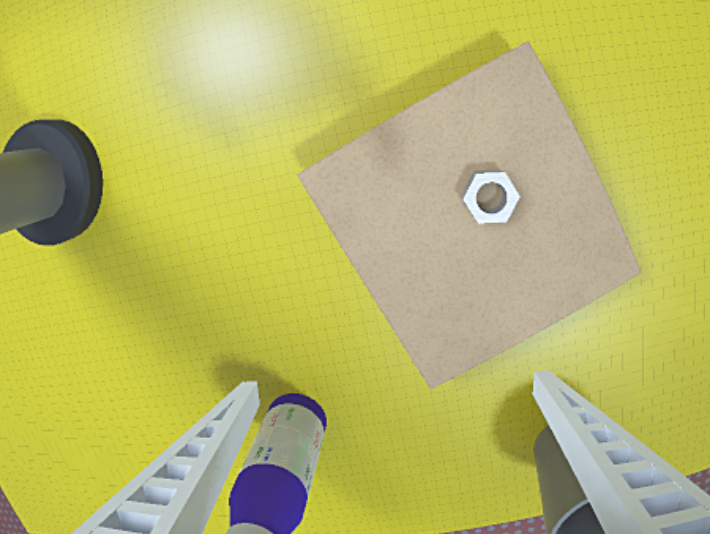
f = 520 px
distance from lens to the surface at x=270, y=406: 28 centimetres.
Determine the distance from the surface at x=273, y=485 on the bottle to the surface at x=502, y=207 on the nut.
approximately 15.2 centimetres
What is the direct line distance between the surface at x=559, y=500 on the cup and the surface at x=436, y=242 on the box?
approximately 13.5 centimetres
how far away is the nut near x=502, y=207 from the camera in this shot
approximately 20.4 centimetres
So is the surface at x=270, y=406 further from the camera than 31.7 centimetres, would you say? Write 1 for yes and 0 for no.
0
